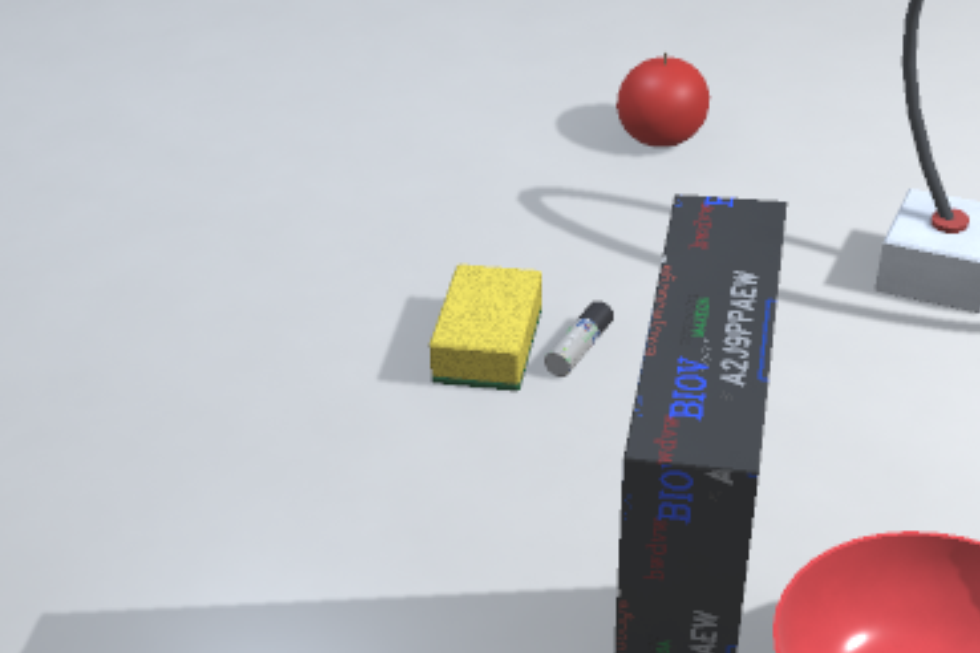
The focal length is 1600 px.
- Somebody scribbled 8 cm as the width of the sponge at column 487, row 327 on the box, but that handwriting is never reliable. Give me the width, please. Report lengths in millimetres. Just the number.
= 72
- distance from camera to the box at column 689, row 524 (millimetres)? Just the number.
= 676
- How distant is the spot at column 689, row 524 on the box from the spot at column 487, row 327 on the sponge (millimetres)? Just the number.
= 481
